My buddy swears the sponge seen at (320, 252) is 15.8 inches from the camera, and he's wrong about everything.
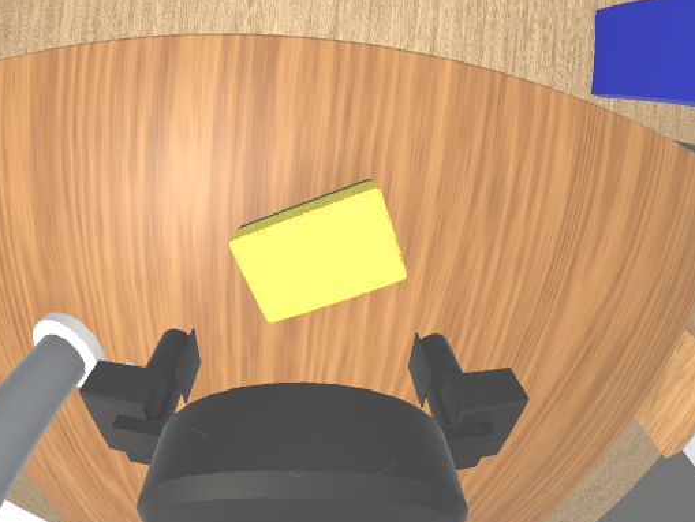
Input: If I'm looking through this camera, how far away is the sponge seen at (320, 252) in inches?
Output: 9.4 inches
